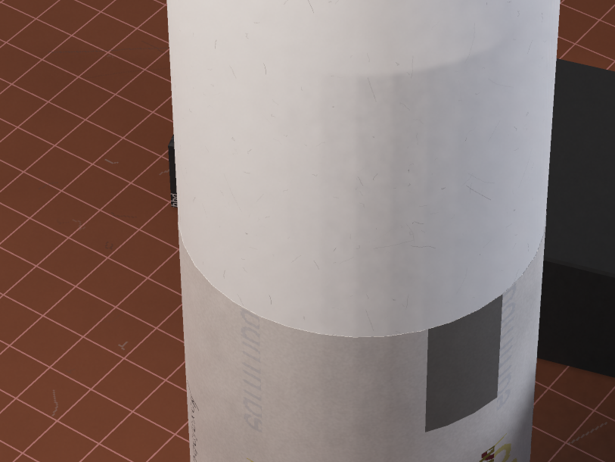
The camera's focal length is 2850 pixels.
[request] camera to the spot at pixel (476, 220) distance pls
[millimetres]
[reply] 637 mm
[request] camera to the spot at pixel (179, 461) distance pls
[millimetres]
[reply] 833 mm
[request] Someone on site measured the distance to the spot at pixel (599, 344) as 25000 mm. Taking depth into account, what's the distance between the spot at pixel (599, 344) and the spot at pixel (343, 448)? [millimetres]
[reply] 190 mm
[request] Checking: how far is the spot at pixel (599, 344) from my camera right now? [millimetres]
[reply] That 25000 mm doesn't fit this picture. I'd estimate 849 mm.
